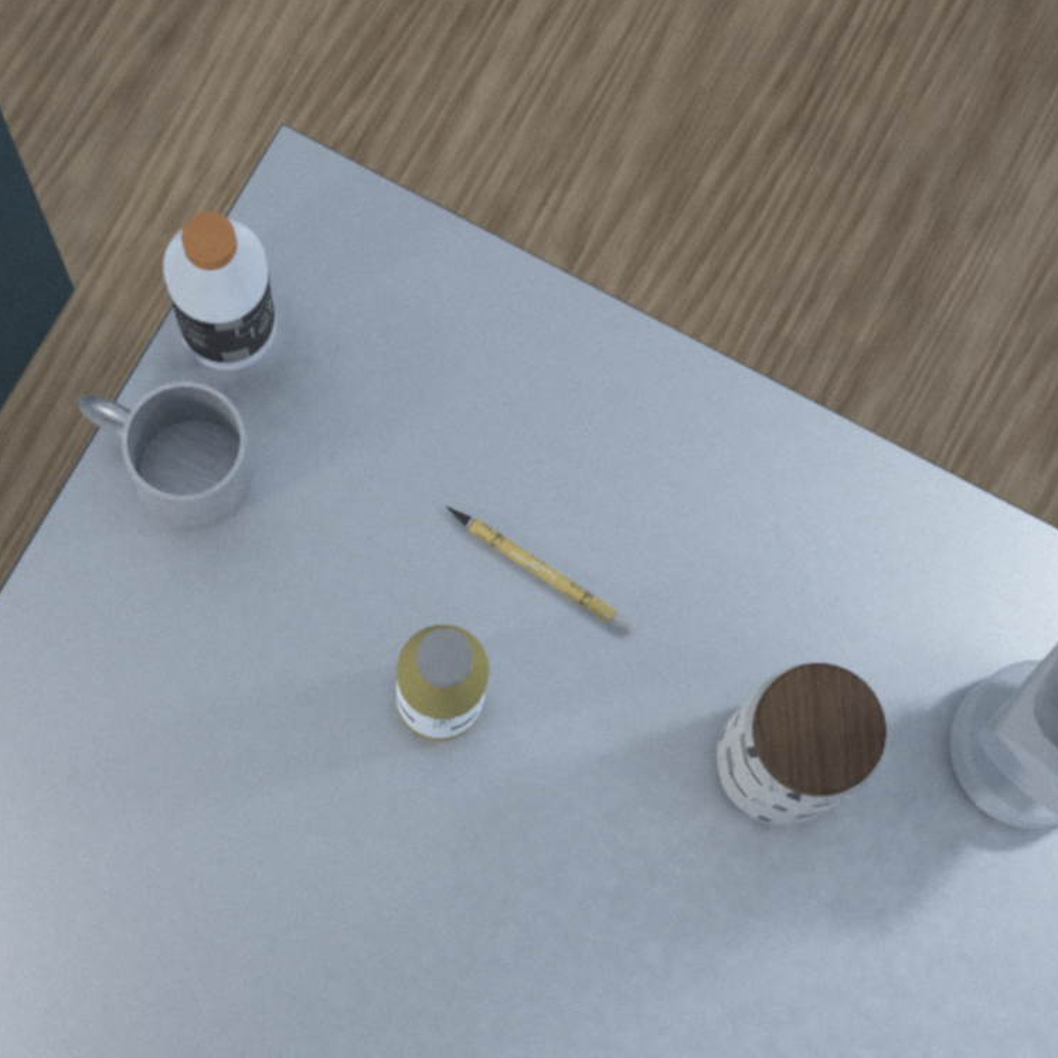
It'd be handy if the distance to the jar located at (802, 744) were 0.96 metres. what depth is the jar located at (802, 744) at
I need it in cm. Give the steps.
Physical span ≈ 7.5 cm
Edge pixels: (752, 695), (851, 794)
Span in pixels = √((851 − 752)² + (794 − 695)²) = 140 px
Focal length ≈ 2370 px
Distance = focal length × physical span ÷ span in pixels = 2370 × 7.5 ÷ 140 = 127.0 cm
